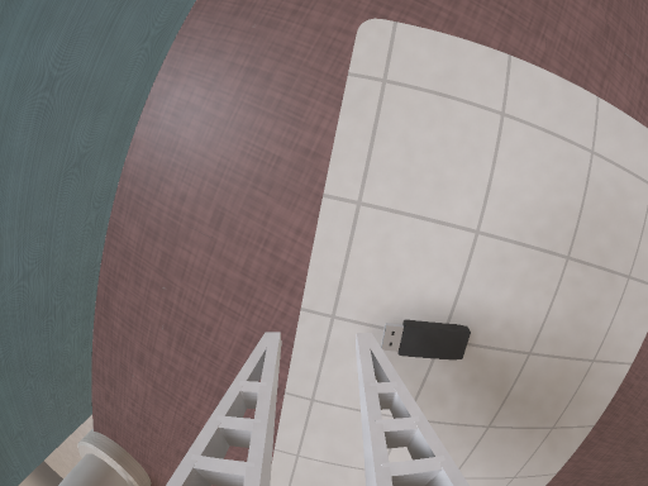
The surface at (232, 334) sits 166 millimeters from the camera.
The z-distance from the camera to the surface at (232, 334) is 166 millimeters.
